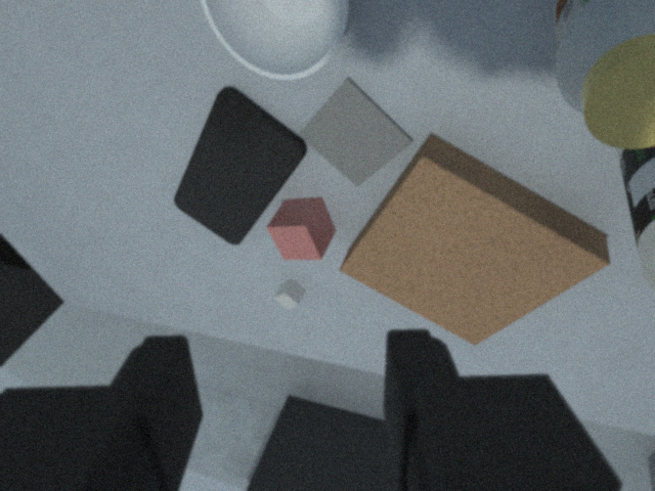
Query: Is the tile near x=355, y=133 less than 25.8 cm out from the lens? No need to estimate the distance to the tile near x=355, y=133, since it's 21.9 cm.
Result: yes
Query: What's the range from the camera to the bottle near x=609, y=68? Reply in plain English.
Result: Seen from the camera, the bottle near x=609, y=68 lies at a depth of 9.4 cm.
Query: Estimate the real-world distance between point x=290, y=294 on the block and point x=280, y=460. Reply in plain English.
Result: From point x=290, y=294 on the block to point x=280, y=460 it is 143.4 cm.
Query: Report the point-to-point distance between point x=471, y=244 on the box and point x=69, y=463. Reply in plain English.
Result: The 3D distance between point x=471, y=244 on the box and point x=69, y=463 comes to 20.1 cm.
